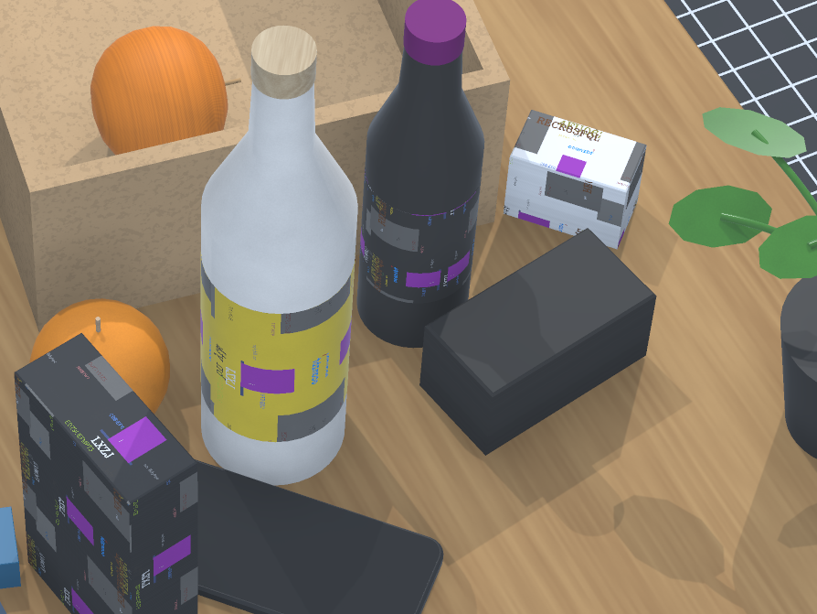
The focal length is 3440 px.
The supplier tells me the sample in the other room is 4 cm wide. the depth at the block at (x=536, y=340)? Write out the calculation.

Actual size ~ 7.6 cm
Edge pixels: (500, 280), (574, 399)
Size in pixels = sqrt((574 - 500)**2 + (399 - 280)**2) = 140 px
Distance = focal length * actual size / size in pixels = 3440 * 7.6 / 140 = 186.7 cm
